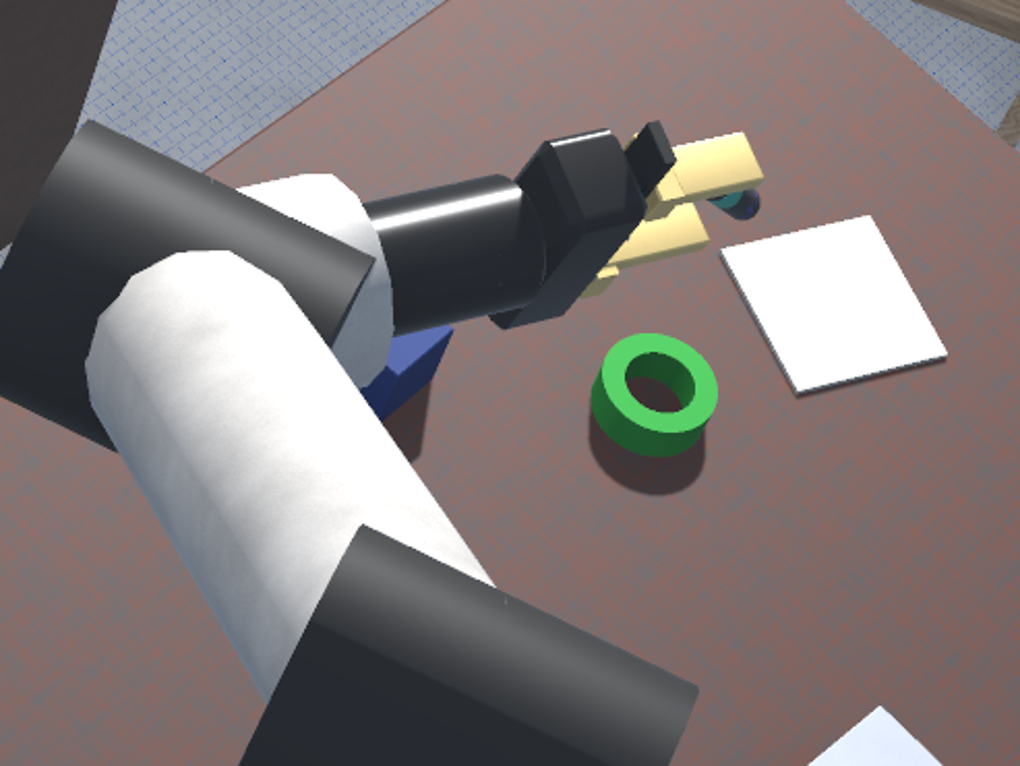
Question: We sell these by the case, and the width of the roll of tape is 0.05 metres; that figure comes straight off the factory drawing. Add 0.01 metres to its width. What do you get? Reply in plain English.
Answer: That would be 0.06 metres.

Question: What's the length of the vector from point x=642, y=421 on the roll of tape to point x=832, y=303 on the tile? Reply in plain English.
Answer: 0.13 metres

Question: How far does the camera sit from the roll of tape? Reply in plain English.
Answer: 2.17 metres.

